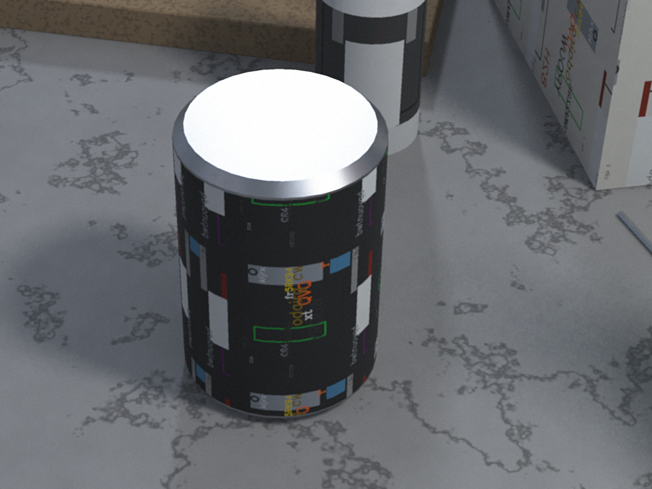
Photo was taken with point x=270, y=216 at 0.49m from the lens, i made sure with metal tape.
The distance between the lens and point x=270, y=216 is 0.49m.
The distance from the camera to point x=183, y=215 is 0.516m.
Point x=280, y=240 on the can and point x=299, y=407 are 0.08m apart.
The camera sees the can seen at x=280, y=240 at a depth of 0.496m.
